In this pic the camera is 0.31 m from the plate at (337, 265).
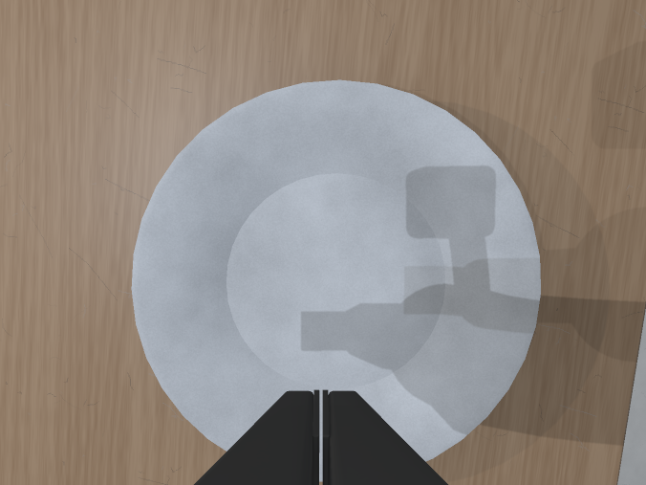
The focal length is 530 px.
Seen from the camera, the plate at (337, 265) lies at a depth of 0.31 m.
